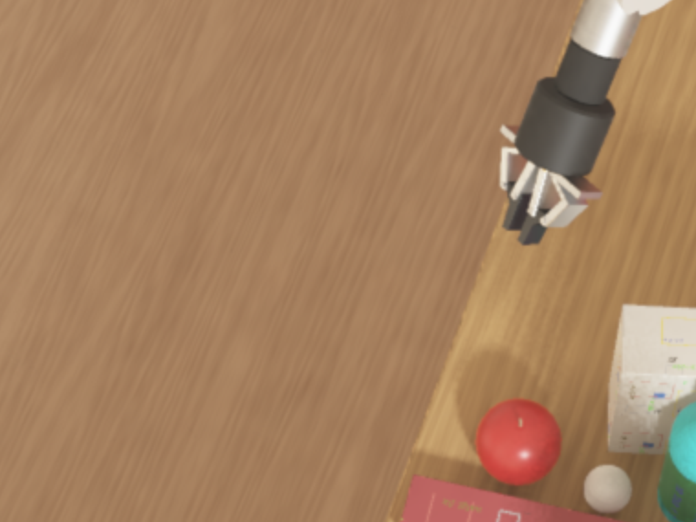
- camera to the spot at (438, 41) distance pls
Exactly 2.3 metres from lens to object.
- 2.3 metres
